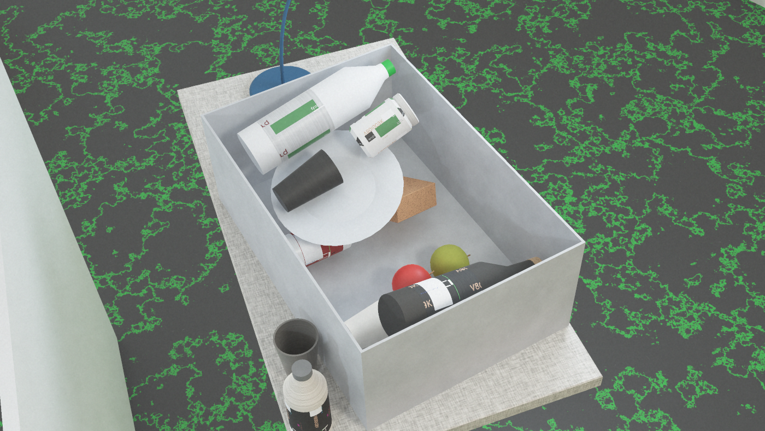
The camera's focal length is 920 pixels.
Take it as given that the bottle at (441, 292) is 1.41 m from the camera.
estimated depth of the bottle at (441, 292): 1.41 m
